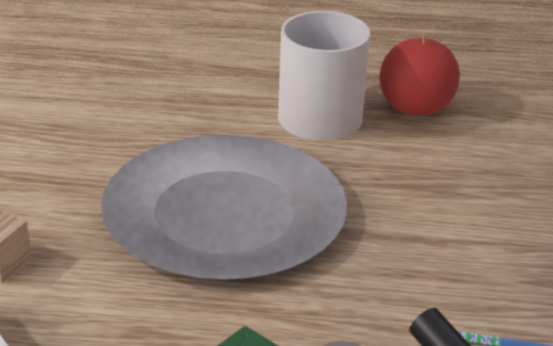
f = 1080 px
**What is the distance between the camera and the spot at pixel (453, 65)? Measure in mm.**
1072 mm

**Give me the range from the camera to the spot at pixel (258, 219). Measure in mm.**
944 mm

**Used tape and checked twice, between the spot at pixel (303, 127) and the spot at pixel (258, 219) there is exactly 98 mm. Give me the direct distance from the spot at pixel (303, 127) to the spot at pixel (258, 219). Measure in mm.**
98 mm

